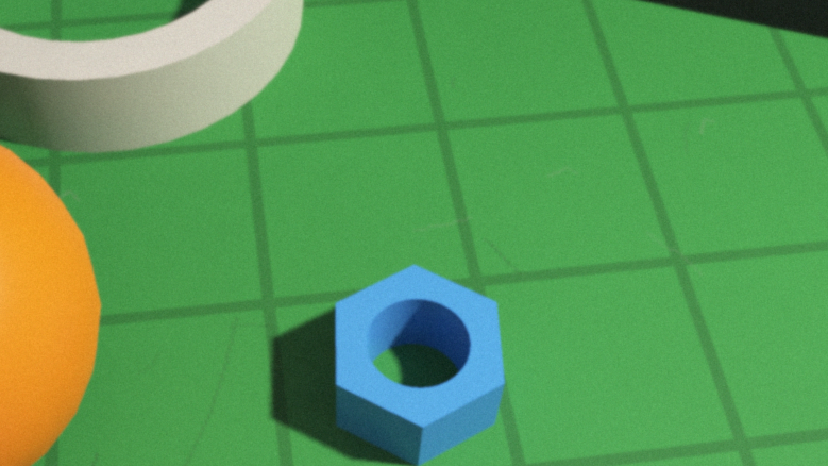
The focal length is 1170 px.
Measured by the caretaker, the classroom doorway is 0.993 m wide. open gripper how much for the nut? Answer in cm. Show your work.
Depth ≈ 22.4 cm
Endpoints: (336, 365), (502, 365)
Size in pixels = 502 - 336 = 166 px
Actual size = depth · size in pixels / focal length = 22.4 · 166 / 1170 = 3.2 cm
